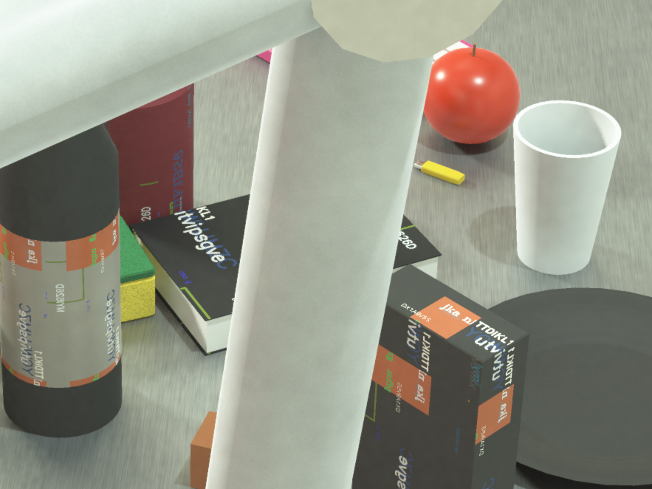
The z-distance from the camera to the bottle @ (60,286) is 57.7 inches.
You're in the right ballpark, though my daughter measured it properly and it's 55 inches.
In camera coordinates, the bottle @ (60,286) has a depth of 55 inches.
